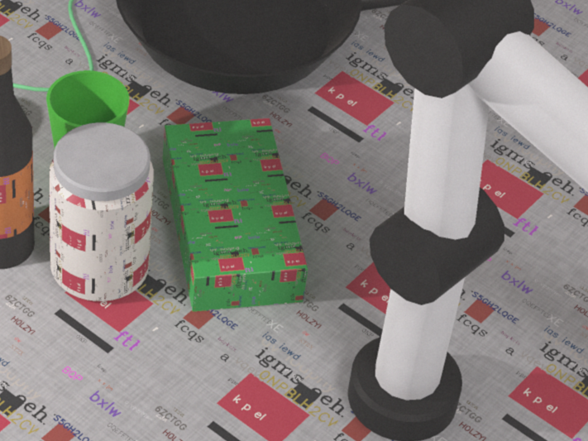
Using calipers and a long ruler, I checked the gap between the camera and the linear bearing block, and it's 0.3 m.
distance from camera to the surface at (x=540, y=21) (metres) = 1.88
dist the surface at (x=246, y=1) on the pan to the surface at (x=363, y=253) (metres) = 0.34
